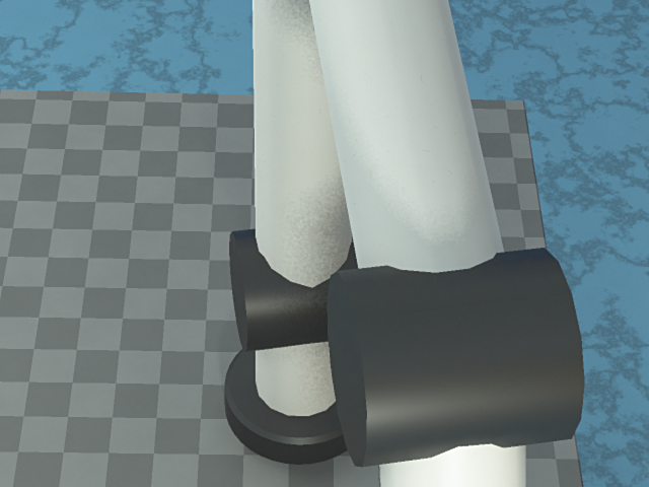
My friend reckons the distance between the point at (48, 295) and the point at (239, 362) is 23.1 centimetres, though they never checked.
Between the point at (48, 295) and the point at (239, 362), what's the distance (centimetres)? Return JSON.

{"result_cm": 20.9}

